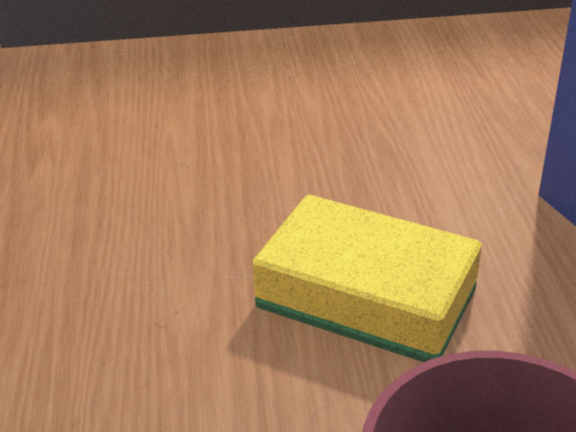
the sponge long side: 100 millimeters
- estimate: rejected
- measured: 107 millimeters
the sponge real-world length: 107 millimeters
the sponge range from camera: 448 millimeters
